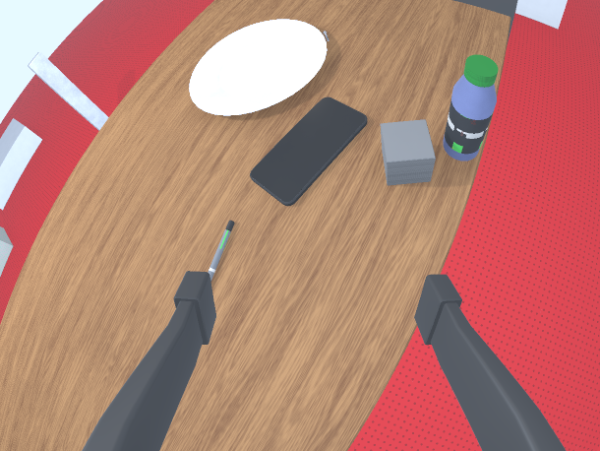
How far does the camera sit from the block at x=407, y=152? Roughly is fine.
30 centimetres

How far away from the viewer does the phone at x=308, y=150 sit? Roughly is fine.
38 centimetres

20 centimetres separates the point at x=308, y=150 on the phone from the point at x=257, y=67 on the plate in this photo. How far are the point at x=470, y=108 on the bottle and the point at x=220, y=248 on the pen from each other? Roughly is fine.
30 centimetres

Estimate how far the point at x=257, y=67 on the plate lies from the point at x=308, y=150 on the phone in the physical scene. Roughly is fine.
20 centimetres

